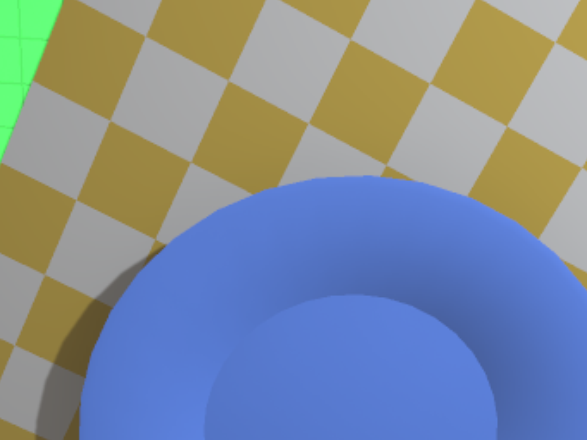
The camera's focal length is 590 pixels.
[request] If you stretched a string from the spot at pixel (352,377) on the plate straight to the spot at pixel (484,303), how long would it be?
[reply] around 2in
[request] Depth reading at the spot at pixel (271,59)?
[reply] around 7.4in
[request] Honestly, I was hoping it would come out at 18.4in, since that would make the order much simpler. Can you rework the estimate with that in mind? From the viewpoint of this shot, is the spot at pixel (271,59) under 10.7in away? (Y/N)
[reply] Y
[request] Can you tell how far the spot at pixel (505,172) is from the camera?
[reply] around 7.4in
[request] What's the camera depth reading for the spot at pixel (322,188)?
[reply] around 6.9in
